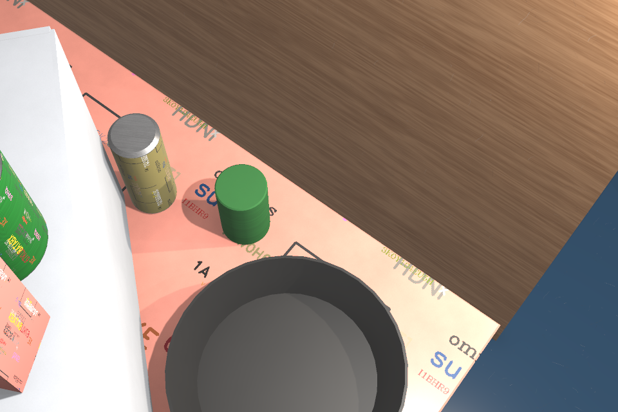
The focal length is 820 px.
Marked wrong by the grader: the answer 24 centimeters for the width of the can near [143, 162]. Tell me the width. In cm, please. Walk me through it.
Depth ~ 84.8 cm
Edges: (119, 170), (167, 156)
Apparent size = sqrt((167 - 119)**2 + (170 - 156)**2) = 50 px
Real size = depth * apparent size / focal length = 84.8 * 50 / 820 = 5.2 cm
